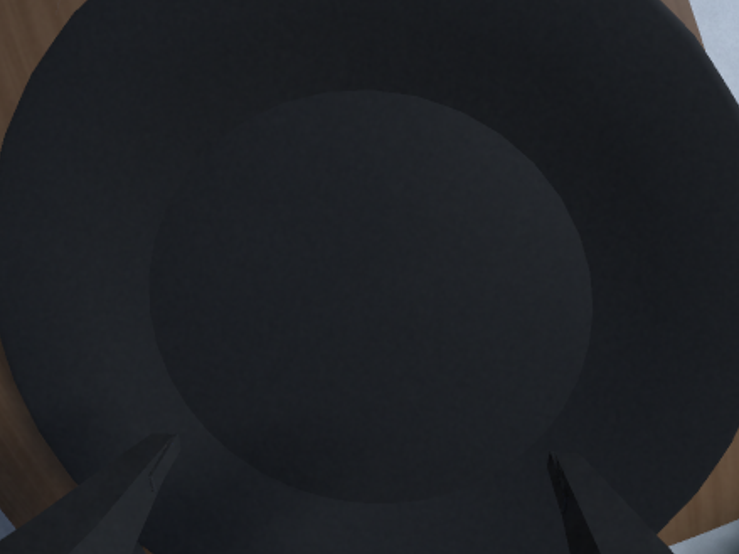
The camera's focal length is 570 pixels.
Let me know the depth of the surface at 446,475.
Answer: 18.2 centimetres
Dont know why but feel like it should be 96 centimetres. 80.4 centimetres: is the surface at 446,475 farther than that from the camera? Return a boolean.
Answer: false
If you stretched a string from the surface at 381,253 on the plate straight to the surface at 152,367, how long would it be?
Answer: 8.7 centimetres
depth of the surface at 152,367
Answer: 17.8 centimetres
